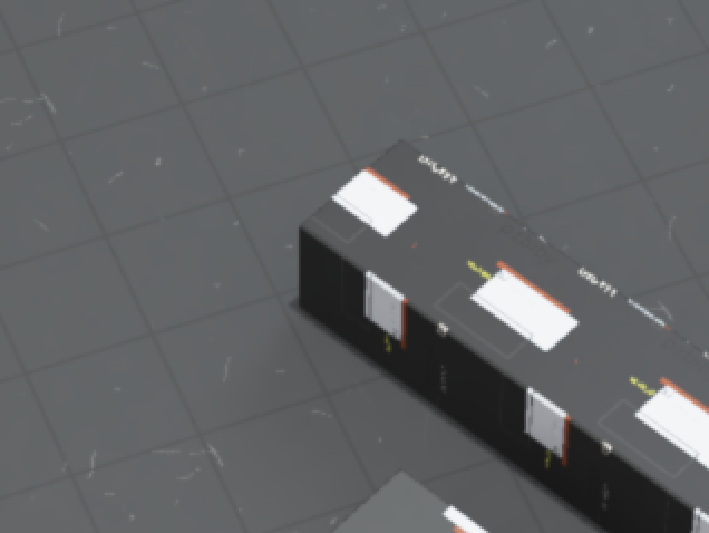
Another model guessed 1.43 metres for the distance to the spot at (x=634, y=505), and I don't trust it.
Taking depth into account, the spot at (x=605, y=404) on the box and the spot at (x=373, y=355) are 0.09 metres apart.
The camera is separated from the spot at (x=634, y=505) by 1.54 metres.
